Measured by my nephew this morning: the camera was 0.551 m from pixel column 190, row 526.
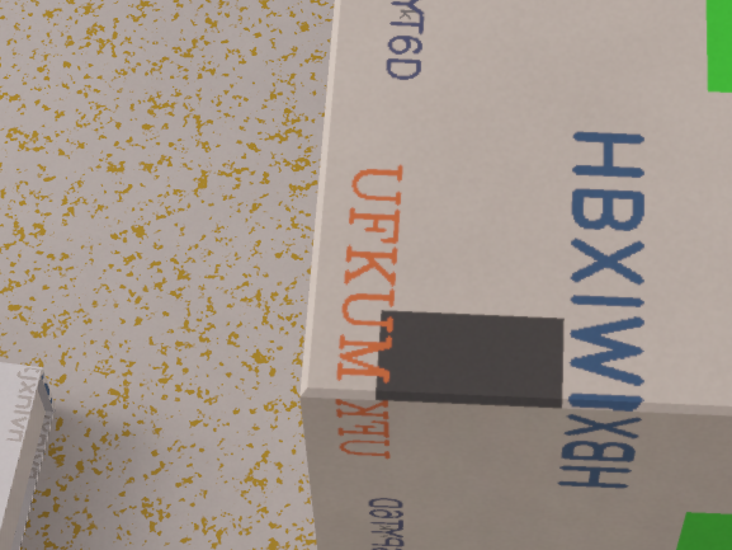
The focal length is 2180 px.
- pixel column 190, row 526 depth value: 0.551 m.
